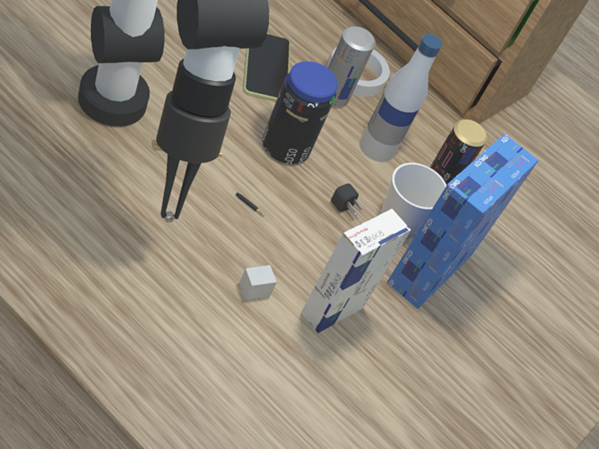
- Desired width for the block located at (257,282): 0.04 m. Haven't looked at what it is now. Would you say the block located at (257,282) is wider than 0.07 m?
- no
